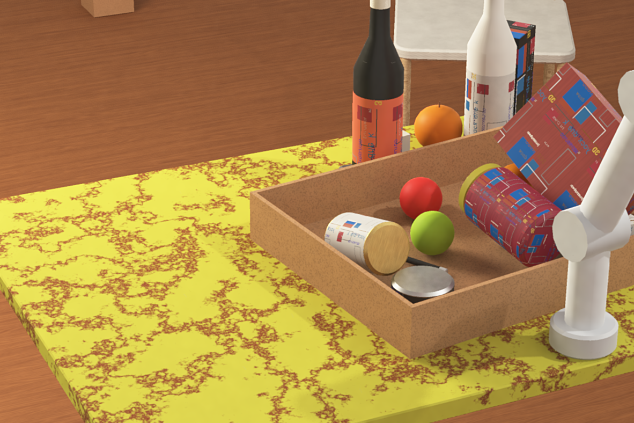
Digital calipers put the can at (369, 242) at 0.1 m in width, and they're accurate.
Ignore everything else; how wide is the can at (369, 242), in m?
No need to estimate: it's 0.1 m.
